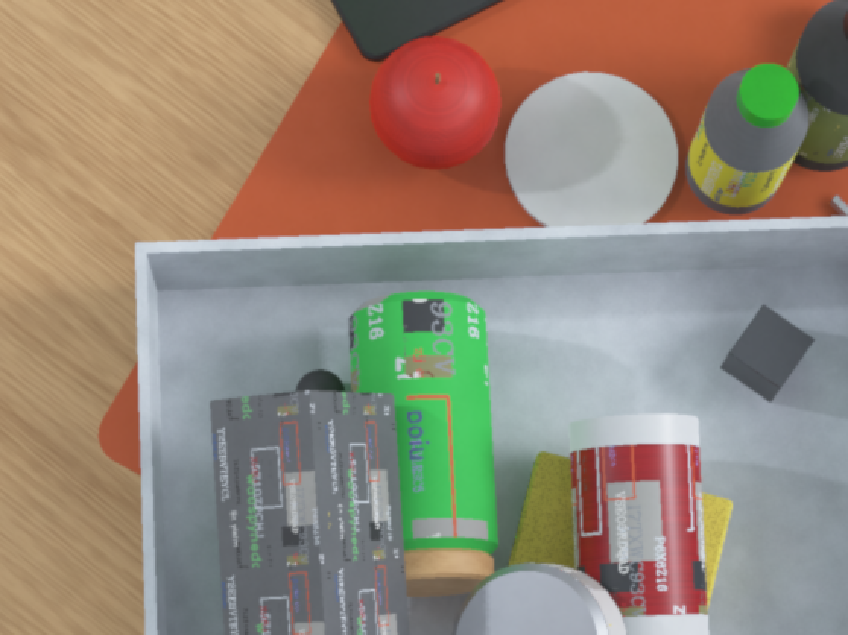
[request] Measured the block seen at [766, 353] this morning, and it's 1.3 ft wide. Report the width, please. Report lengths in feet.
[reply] About 0.1 ft, going by the photo. Is 1.3 ft a typo?
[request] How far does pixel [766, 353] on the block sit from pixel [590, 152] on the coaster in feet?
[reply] 0.5 ft
